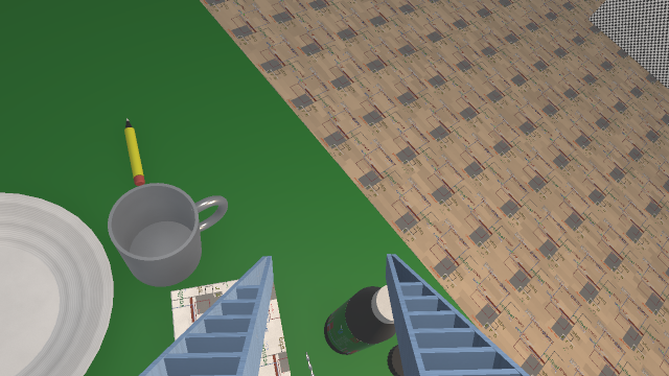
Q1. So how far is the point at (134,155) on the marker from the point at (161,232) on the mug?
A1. The distance is about 4 inches.

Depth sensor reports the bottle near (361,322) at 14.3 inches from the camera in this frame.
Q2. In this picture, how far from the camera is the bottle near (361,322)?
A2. No need to estimate: it's 14.3 inches.

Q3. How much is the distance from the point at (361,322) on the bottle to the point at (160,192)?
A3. 9.1 inches

